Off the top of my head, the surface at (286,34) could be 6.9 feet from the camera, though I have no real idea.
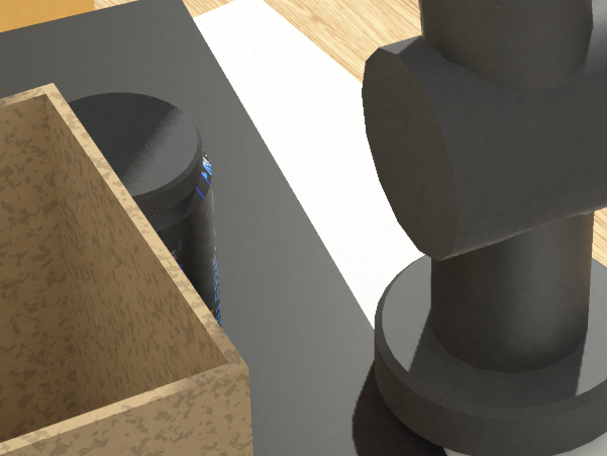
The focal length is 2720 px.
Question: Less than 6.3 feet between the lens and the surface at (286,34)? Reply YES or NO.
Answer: YES.

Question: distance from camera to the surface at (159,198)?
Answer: 4.1 feet.

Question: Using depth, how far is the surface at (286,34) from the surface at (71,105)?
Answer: 1 foot.

